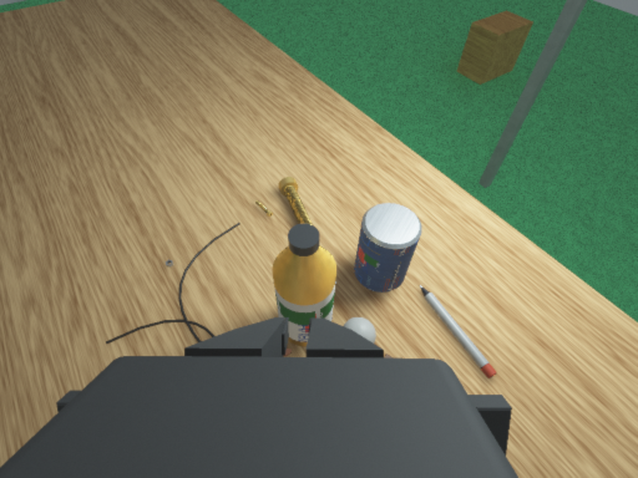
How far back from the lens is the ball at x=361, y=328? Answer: 17.4 in
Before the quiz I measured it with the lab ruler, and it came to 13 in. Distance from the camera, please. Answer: 13 in
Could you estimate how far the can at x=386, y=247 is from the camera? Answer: 12.9 in
